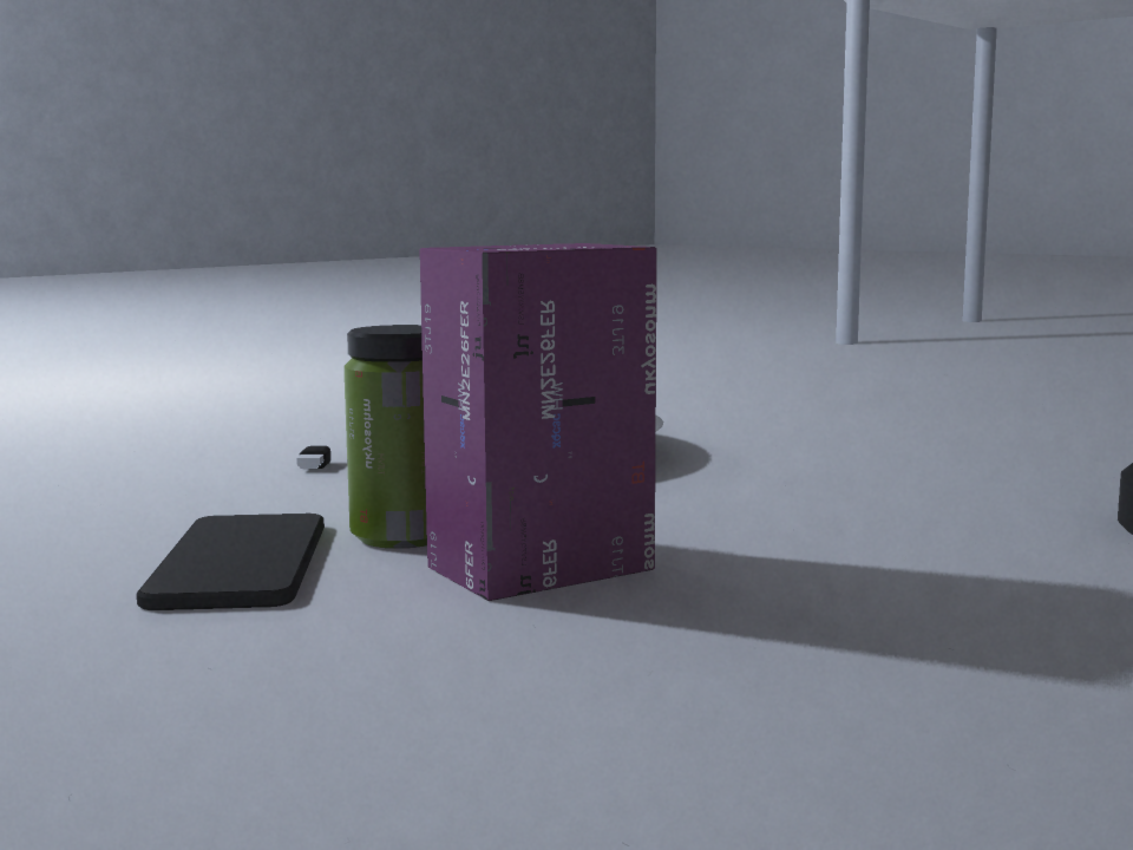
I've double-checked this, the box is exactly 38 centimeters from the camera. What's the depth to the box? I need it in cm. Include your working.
Distance from the camera ≈ 38.0 cm (your figure)
There's nothing to calculate: the depth is 38.0 cm.
